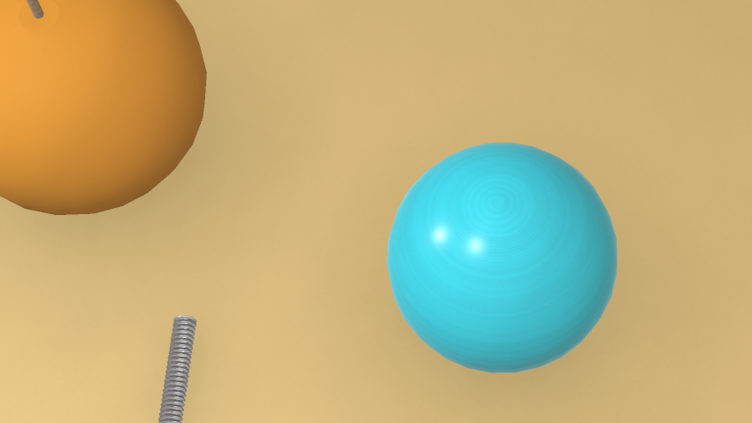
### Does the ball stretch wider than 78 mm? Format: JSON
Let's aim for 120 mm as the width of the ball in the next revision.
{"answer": false}

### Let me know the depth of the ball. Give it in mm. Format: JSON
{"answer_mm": 424}

